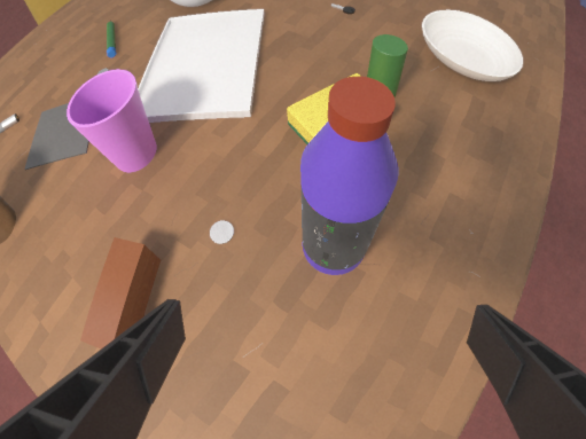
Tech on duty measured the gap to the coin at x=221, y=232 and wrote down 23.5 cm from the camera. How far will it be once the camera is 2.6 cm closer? 20.9 cm.
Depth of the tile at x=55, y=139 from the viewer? 28.1 cm.
